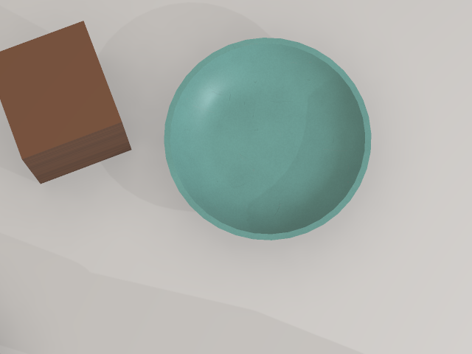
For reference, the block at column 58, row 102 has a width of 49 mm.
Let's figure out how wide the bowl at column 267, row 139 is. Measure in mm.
approximately 102 mm

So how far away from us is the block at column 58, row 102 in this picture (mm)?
approximately 637 mm

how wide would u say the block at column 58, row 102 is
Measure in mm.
49 mm

